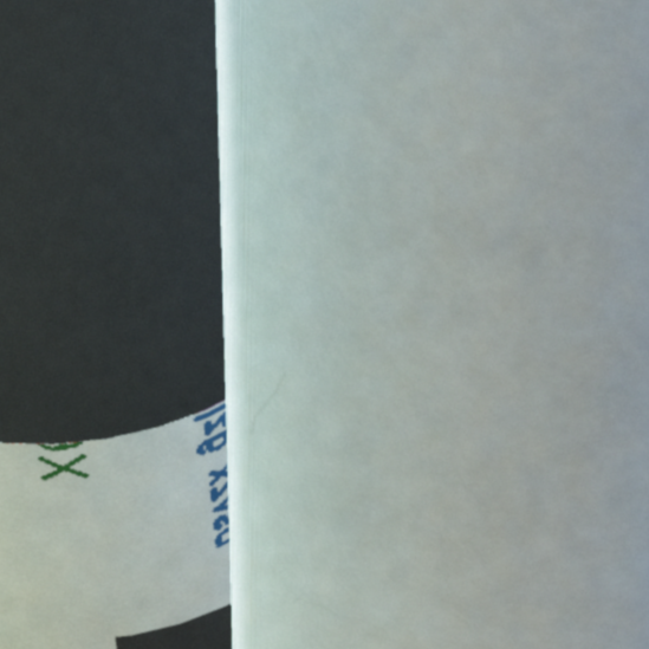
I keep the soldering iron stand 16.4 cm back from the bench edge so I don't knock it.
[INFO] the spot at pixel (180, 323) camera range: 38.4 cm.
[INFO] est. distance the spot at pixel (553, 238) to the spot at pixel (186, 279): 18.6 cm.
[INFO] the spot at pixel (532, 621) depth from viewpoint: 22.8 cm.
